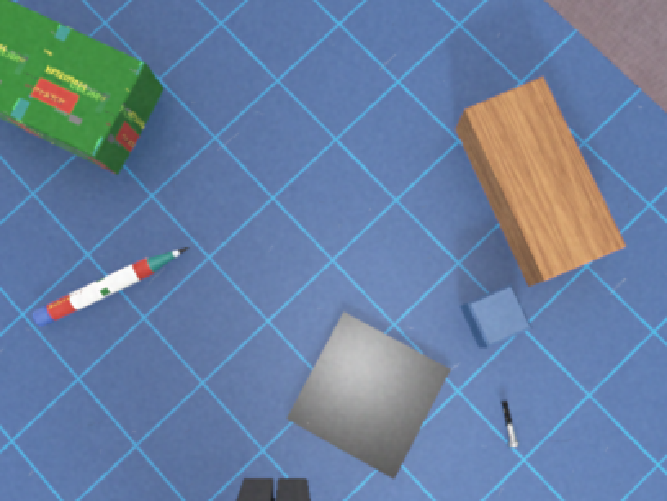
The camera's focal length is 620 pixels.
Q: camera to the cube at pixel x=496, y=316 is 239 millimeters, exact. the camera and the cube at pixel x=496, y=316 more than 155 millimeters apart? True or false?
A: true
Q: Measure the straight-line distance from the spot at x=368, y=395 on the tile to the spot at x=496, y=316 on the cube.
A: 60 millimeters
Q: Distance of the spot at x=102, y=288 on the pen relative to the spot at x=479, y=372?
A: 160 millimeters
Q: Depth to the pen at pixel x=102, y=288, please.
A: 257 millimeters
